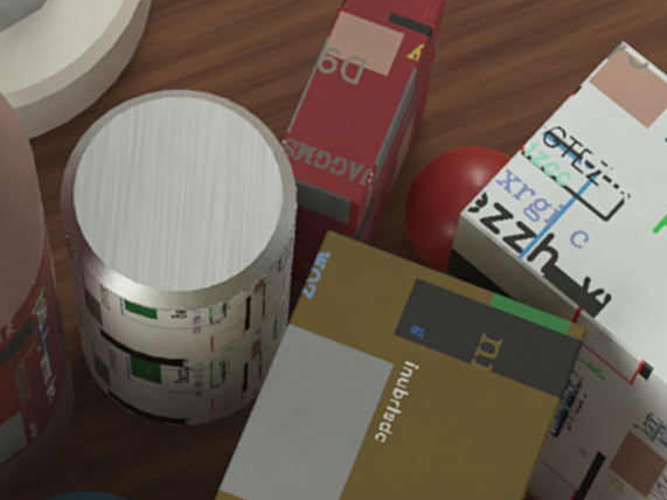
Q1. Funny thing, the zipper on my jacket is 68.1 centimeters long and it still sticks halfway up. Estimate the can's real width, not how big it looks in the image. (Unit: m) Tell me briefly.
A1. The can measures 0.063 metres across.

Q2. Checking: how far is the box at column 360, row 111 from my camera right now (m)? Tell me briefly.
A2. The box at column 360, row 111 has a depth from the camera of 0.765 metres.

